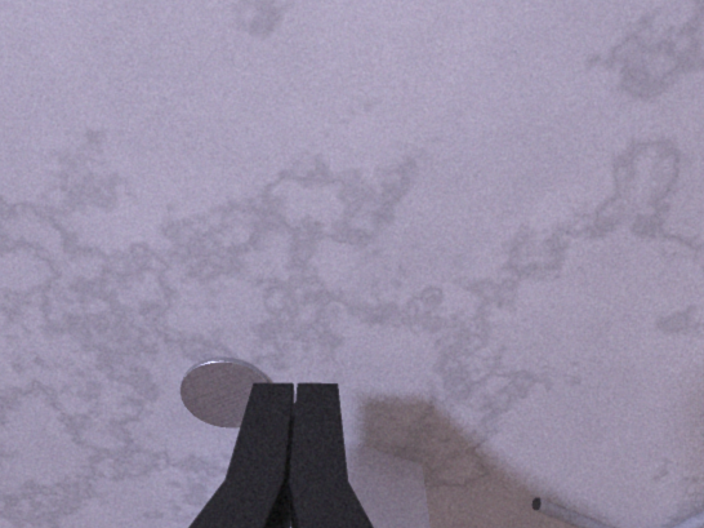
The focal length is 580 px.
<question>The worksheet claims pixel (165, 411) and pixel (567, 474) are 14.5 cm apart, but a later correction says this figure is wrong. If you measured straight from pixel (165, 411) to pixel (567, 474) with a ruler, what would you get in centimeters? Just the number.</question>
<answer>12.4</answer>
